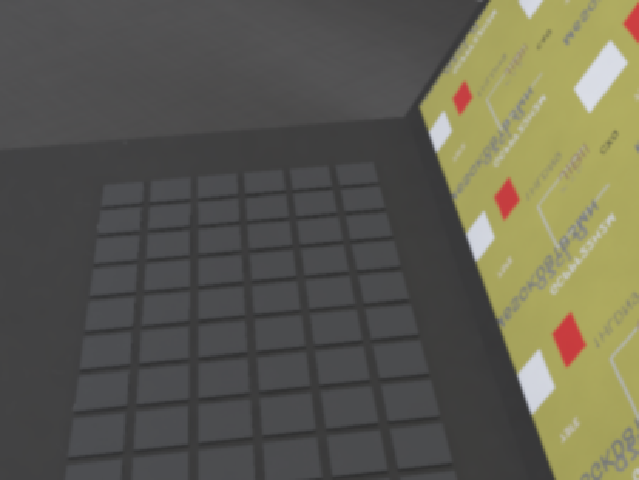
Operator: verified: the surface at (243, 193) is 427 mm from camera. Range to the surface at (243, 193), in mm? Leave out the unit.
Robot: 427
